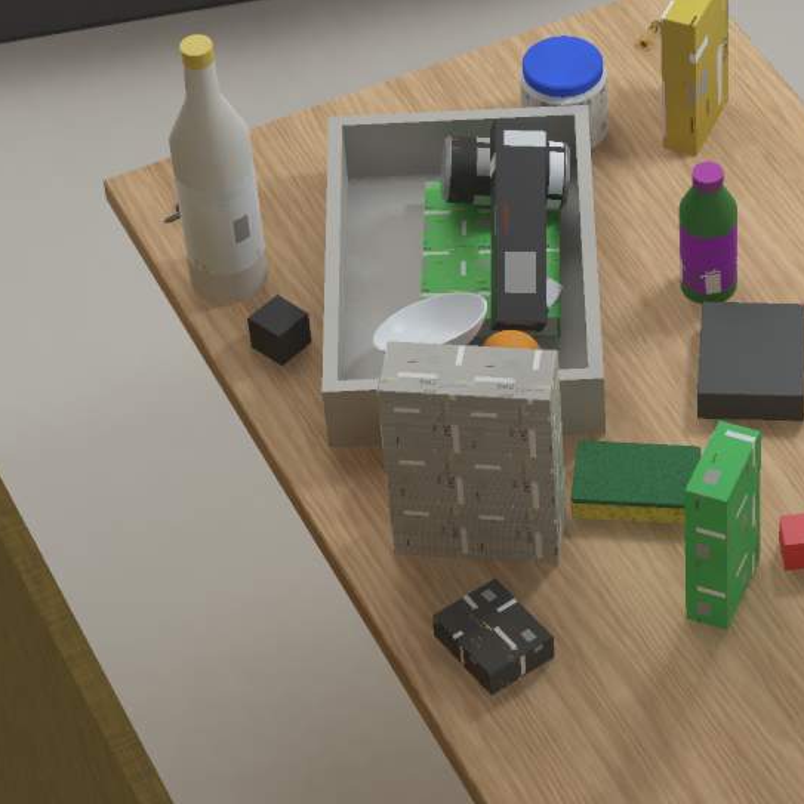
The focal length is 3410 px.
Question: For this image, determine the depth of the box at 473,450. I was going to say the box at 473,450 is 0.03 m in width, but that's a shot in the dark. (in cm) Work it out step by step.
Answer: Physical span ≈ 15.8 cm
Edges: (382, 447), (561, 457)
Span in the image = √((561 - 382)² + (457 - 447)²) = 179 px
Depth = focal length × physical span / span in the image = 3410 × 15.8 / 179 = 301.0 cm
